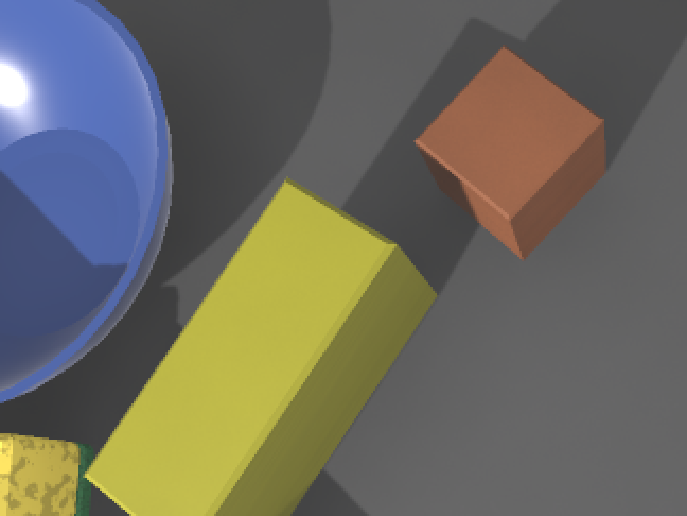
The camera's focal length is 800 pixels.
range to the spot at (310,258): 20 centimeters
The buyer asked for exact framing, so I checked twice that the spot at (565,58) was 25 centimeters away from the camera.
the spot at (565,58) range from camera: 25 centimeters
